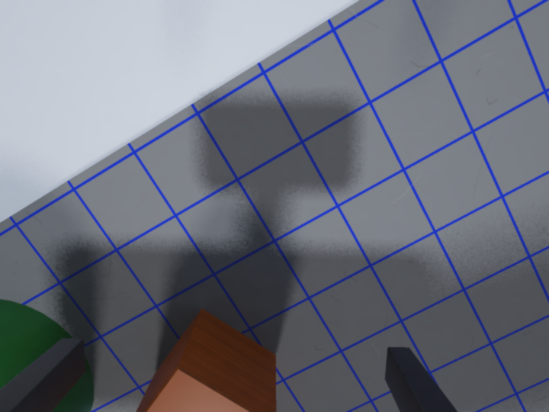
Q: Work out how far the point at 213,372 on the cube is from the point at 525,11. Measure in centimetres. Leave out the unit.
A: 19
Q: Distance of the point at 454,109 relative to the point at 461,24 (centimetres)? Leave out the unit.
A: 3.3
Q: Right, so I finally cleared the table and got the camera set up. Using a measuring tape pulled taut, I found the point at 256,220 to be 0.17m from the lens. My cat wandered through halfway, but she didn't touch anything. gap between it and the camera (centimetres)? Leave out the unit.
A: 17
